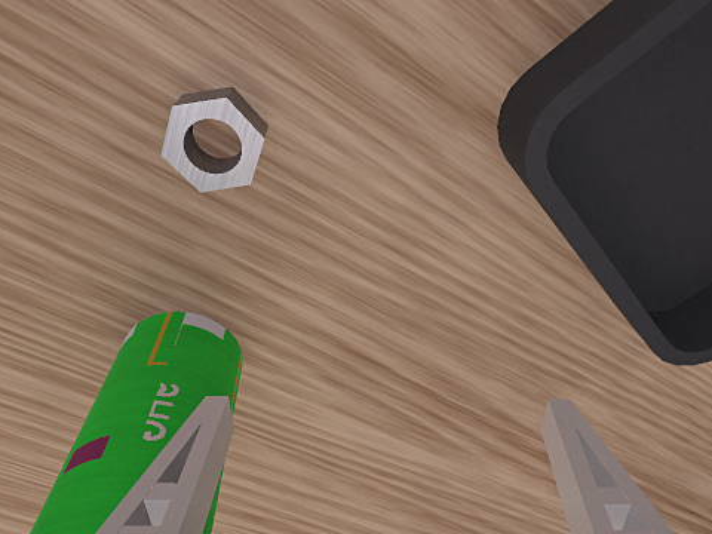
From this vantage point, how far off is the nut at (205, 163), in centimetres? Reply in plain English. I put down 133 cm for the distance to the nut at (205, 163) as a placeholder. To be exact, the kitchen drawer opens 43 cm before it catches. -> Seen from the camera, the nut at (205, 163) lies at a depth of 21.2 cm.
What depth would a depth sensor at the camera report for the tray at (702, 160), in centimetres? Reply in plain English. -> Relative to the camera, the tray at (702, 160) sits at a depth of 22.9 cm.
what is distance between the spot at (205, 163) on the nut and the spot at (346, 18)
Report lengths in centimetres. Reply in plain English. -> The 3D distance between the spot at (205, 163) on the nut and the spot at (346, 18) comes to 7.3 cm.
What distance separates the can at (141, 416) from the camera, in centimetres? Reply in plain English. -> The can at (141, 416) has a depth from the camera of 19.6 cm.
